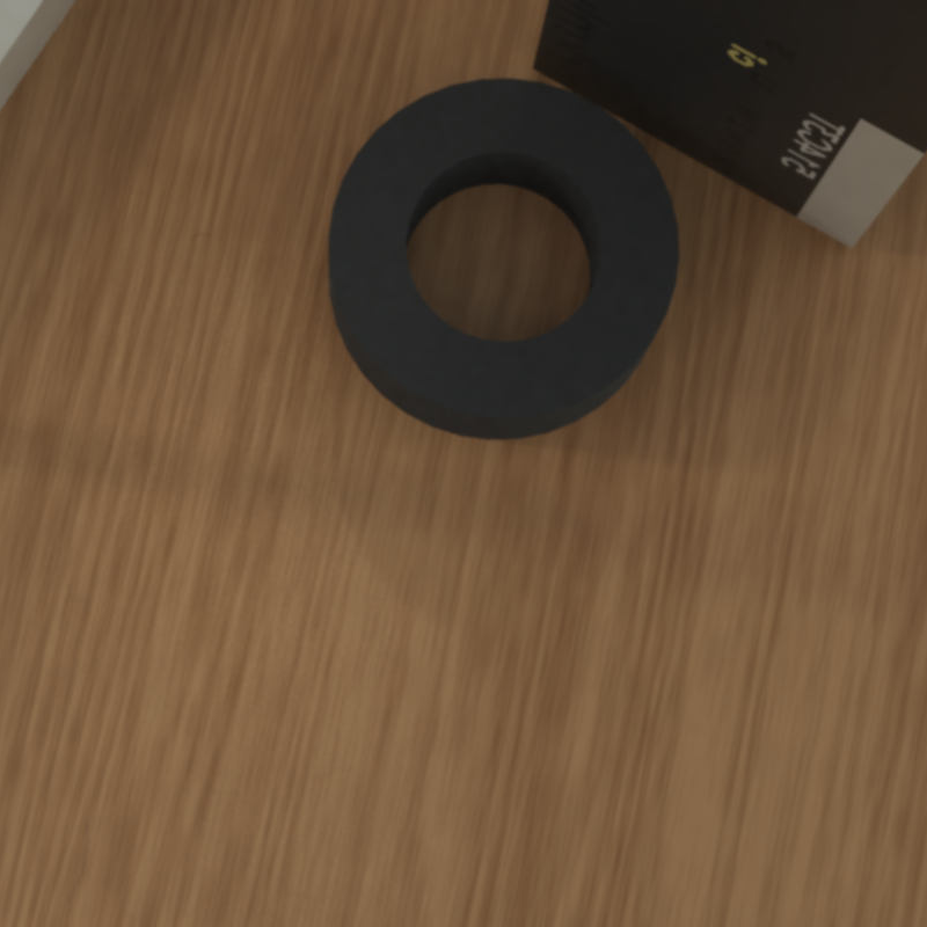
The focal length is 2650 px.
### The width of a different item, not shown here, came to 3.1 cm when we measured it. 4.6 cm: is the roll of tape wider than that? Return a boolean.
True

